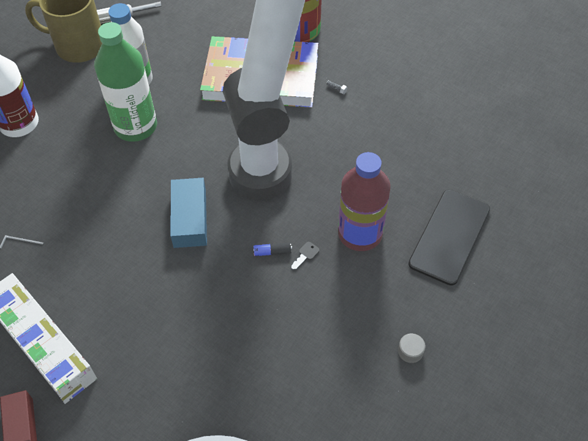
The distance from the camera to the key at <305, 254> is 104 centimetres.
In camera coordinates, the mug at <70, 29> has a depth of 119 centimetres.
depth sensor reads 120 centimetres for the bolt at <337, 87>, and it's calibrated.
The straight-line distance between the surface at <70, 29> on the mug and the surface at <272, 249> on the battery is 48 centimetres.
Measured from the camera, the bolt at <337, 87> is 120 centimetres away.
